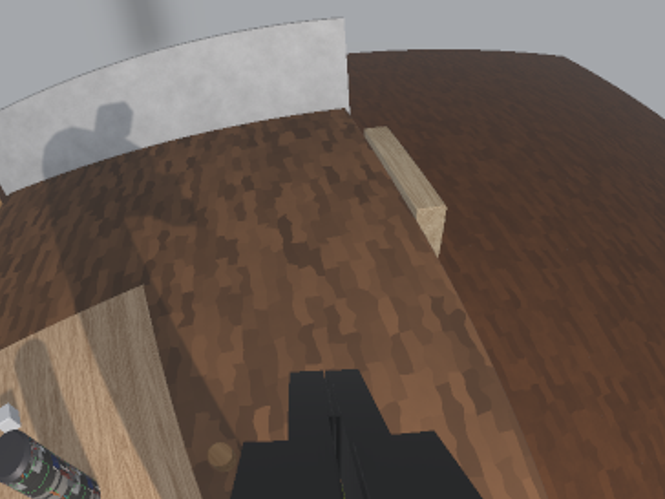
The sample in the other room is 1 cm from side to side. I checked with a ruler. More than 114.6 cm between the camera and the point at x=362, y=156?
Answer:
no
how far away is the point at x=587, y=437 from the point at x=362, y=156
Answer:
about 120.5 cm
